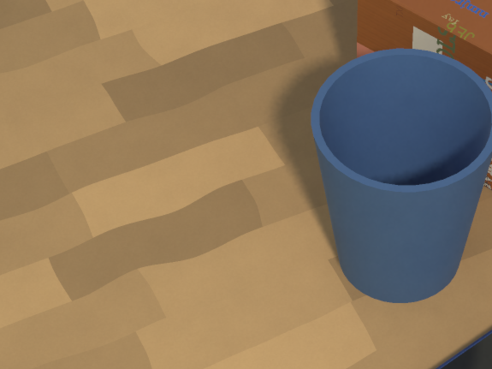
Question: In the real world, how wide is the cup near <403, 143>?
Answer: 2.4 in

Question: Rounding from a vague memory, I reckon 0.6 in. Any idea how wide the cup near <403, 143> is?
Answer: 2.4 in

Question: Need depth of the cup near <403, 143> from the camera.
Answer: 31.2 in

